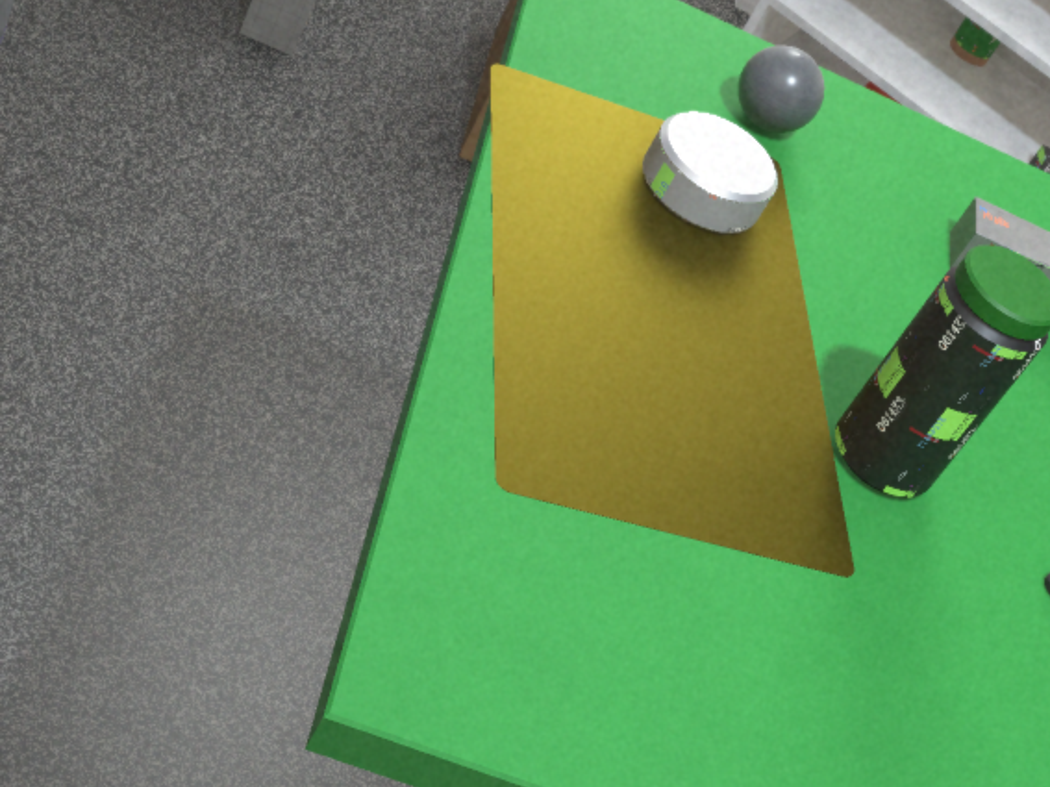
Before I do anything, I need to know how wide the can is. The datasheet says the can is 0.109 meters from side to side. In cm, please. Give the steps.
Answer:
Physical size = 10.9 cm, as given
No estimate is needed, so the answer is 10.9 cm.
